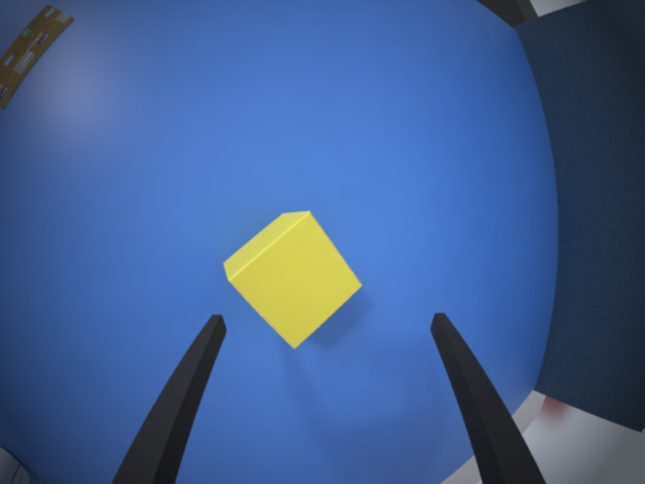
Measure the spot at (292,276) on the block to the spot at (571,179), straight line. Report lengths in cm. 56.2
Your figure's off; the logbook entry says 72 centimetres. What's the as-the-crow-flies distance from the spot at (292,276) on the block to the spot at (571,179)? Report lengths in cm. 72
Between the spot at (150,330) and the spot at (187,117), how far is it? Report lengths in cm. 17
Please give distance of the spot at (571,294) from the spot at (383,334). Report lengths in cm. 64.8
